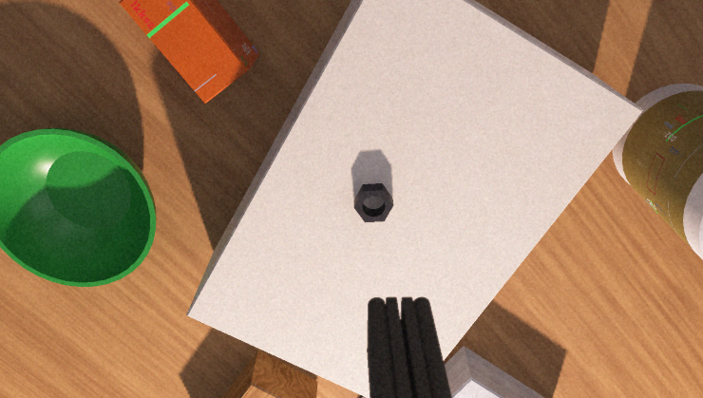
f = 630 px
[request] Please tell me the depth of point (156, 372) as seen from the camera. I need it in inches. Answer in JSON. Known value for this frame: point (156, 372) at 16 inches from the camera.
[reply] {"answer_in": 16}
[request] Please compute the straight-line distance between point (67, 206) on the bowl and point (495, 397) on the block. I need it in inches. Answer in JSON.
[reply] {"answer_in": 10.6}
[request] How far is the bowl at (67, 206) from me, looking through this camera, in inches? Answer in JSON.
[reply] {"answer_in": 13.9}
